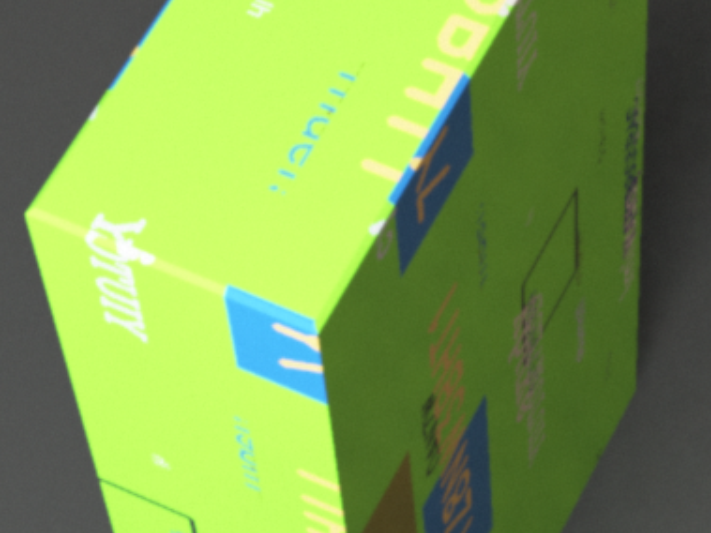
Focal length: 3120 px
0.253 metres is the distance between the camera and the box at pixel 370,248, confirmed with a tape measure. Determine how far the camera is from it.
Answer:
0.253 metres.
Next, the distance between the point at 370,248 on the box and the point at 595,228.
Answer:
0.074 metres.
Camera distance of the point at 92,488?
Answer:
0.372 metres.
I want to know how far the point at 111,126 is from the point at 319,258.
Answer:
0.022 metres.
